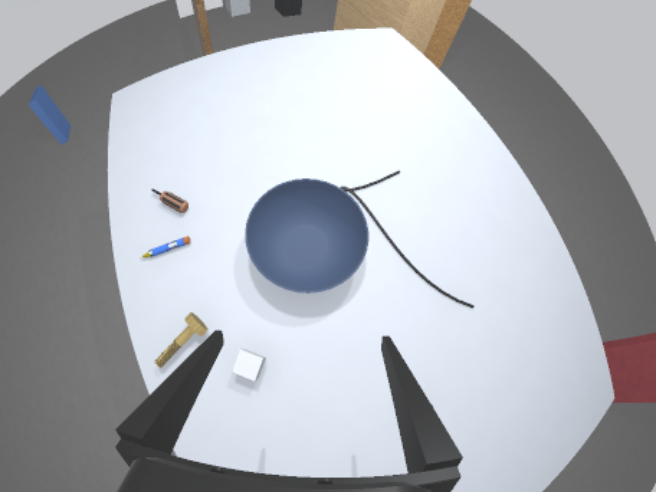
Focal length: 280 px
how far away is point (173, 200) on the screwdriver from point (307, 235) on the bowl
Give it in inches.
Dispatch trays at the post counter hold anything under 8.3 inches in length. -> about 10 inches
